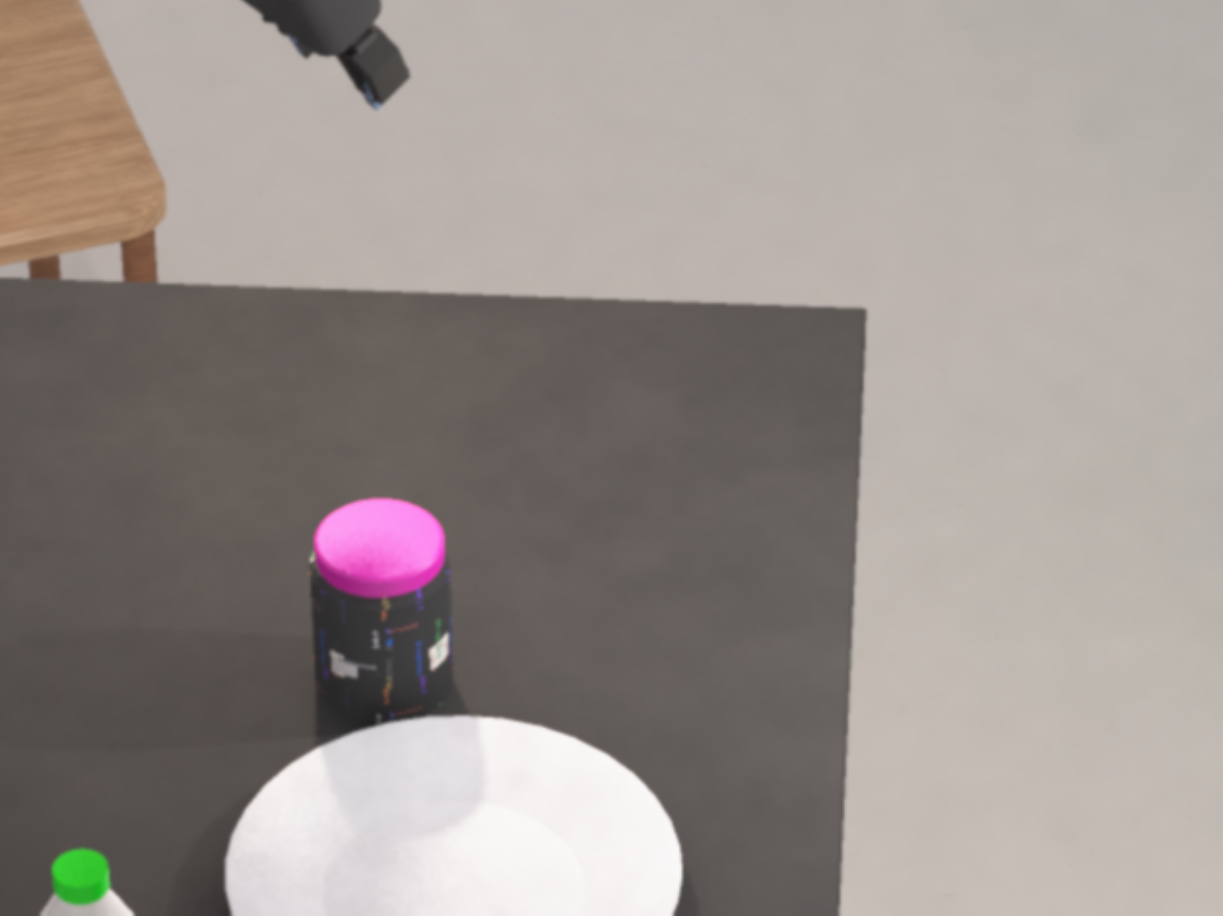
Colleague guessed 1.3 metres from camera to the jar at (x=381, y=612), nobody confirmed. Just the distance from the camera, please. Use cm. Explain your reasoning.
Actual size ≈ 13.2 cm
Endpoints: (377, 499), (386, 722)
Apparent size = √((386 - 377)² + (722 - 499)²) = 223 px
Focal length ≈ 5740 px
Distance = focal length × actual size / apparent size = 5740 × 13.2 / 223 = 339.8 cm
